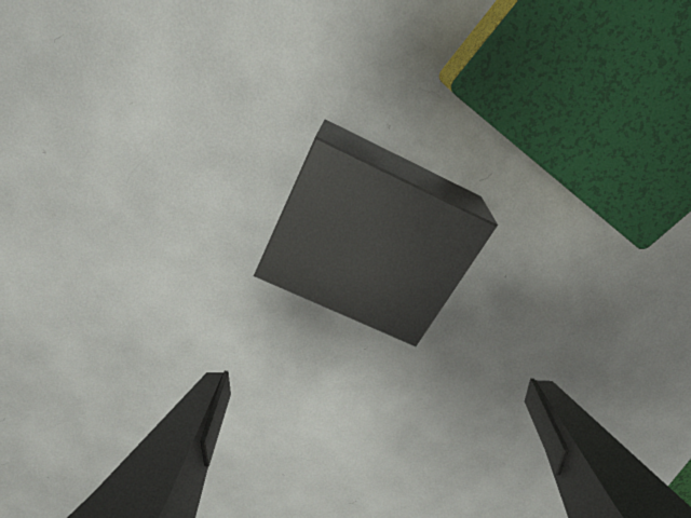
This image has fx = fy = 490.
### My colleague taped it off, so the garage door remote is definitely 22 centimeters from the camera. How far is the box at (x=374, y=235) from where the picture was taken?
Approx. 18.1 centimeters.

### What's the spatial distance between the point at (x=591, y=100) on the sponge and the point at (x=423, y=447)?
Approx. 19.7 centimeters.

